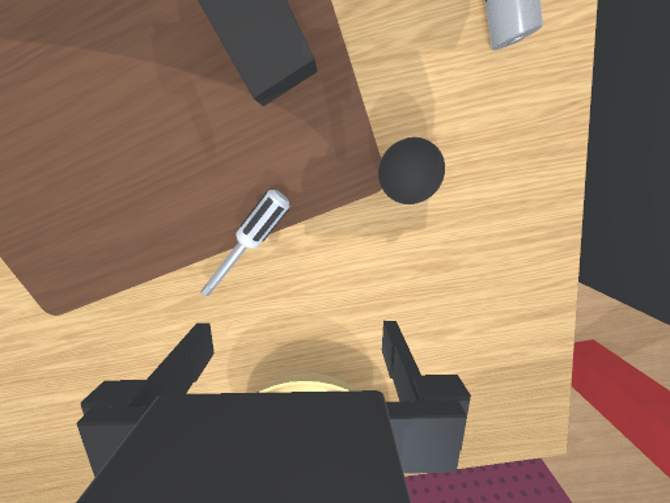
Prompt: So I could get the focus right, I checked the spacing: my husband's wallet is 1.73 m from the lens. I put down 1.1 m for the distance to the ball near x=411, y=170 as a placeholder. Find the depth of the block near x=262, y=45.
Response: 0.155 m

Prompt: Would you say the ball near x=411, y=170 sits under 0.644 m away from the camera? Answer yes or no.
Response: yes

